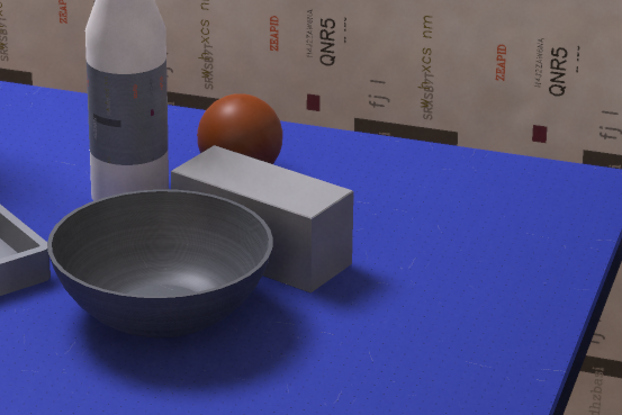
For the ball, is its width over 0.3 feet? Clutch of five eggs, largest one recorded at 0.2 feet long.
No
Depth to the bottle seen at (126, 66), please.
5.2 feet or so.
